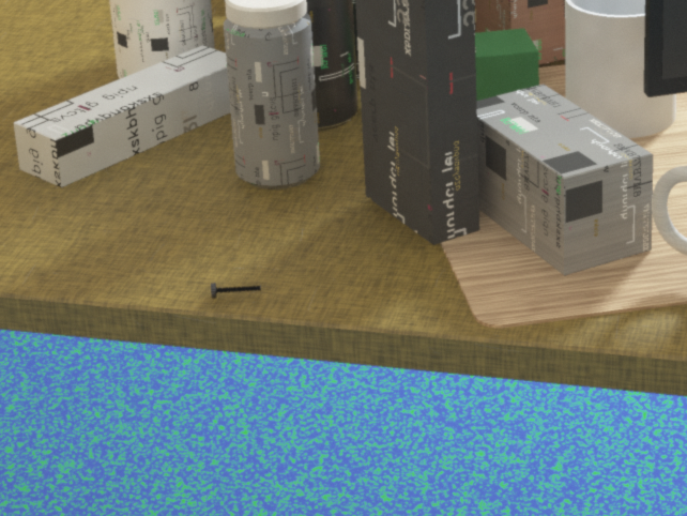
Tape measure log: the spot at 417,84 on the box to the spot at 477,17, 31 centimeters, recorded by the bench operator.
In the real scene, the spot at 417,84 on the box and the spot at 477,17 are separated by 31 centimeters, point to point.
